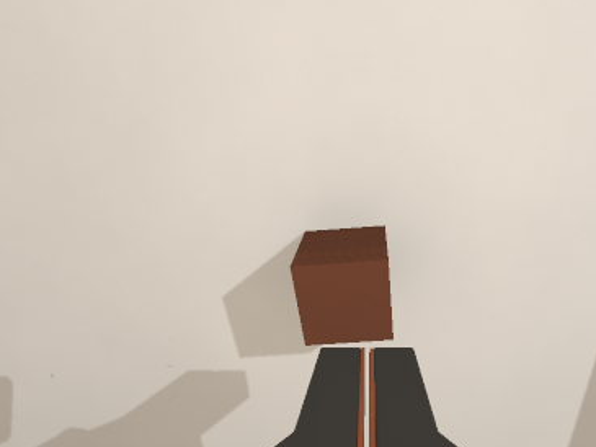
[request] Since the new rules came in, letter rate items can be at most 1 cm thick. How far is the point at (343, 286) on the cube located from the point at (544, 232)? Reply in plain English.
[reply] approx 7.4 cm
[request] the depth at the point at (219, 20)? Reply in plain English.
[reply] Approximately 11.7 cm.
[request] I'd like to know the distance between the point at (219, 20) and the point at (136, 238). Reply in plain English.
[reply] Around 7.5 cm.
